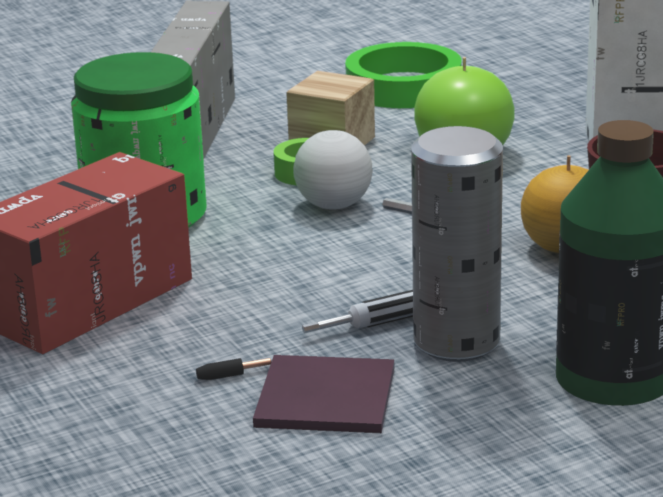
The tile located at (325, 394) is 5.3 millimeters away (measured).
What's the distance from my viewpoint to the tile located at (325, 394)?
About 977 millimeters, going by the photo. Is 5.3 millimeters a typo?
